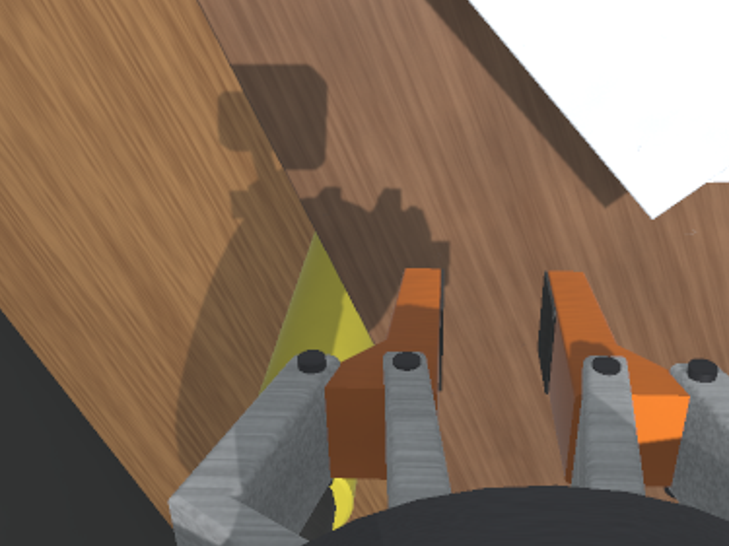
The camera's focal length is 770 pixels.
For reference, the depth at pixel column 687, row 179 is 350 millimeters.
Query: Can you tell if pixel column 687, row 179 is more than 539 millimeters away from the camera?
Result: nope
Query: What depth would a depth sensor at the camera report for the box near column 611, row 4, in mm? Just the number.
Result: 314
